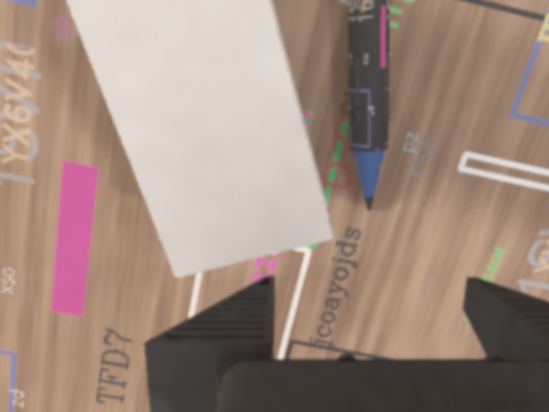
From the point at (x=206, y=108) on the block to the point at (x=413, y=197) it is 11.2 centimeters.
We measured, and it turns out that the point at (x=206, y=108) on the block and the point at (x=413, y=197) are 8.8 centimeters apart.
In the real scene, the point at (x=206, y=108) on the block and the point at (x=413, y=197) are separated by 8.8 centimeters, point to point.
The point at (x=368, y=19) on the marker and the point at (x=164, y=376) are 10.5 centimeters apart.
